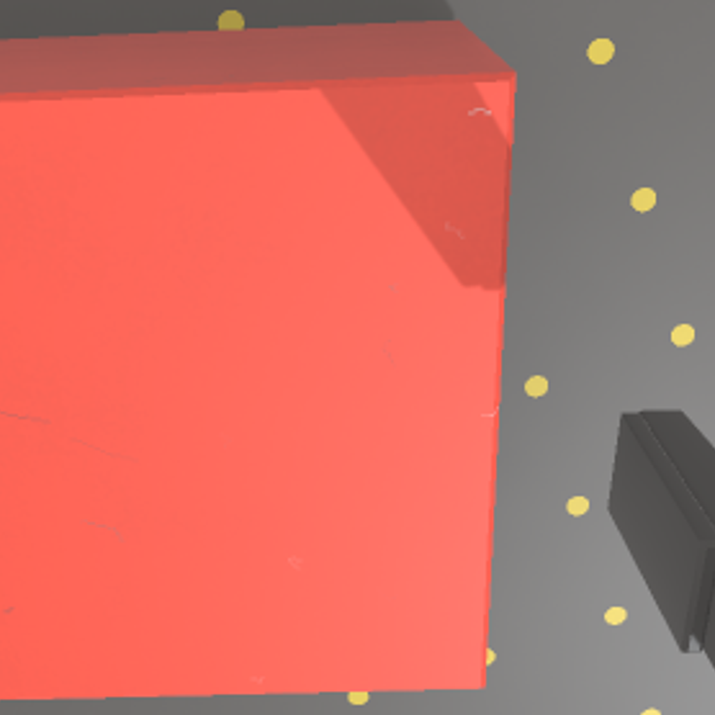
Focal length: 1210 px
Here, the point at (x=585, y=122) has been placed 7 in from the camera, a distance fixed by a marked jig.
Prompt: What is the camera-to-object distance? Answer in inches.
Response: 7 in.

